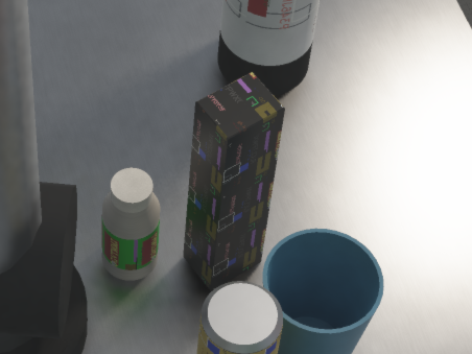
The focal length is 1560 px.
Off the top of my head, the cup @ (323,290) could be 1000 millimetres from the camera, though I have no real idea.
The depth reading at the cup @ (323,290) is 1122 millimetres.
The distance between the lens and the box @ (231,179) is 1050 millimetres.
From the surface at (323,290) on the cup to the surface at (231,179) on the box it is 131 millimetres.
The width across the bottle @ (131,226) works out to 41 millimetres.
